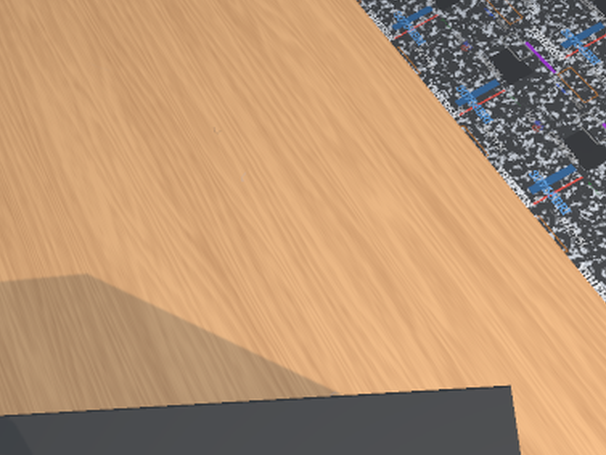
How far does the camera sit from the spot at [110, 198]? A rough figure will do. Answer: 14 in
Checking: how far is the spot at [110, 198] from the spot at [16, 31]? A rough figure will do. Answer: 5 in
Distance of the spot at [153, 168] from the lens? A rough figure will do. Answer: 14 in
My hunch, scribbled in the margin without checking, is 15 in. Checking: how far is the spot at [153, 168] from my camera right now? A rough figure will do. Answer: 14 in
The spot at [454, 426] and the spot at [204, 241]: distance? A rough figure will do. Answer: 6 in
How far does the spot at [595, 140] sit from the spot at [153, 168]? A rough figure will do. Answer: 40 in
